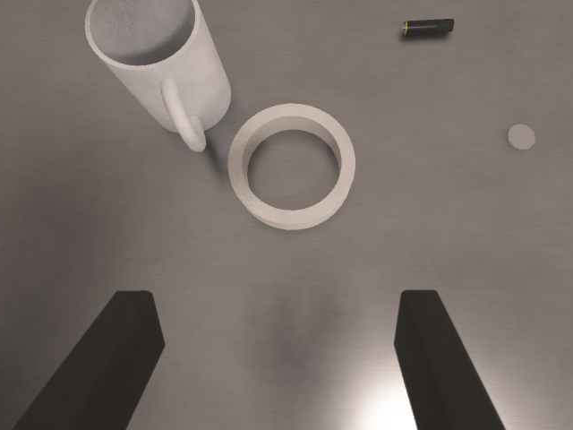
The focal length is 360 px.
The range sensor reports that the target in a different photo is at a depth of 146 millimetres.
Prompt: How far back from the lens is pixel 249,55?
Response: ~320 millimetres.

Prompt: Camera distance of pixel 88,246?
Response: ~292 millimetres.

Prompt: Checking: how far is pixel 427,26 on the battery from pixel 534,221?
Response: ~190 millimetres.

